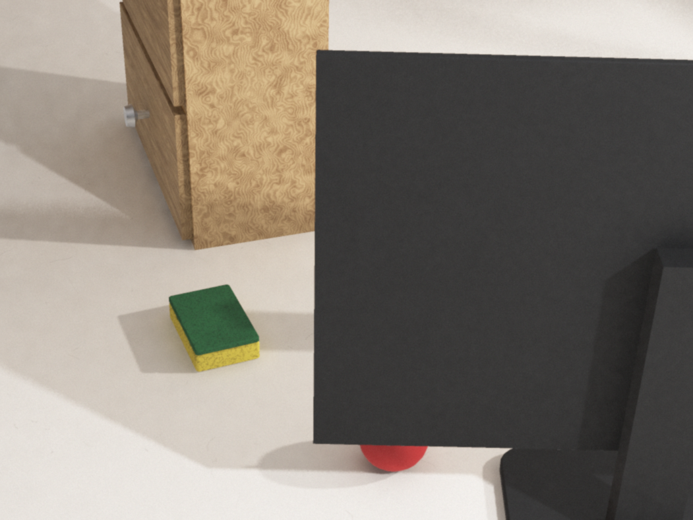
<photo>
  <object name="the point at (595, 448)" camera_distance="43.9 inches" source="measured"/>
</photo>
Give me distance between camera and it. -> 43.9 inches.
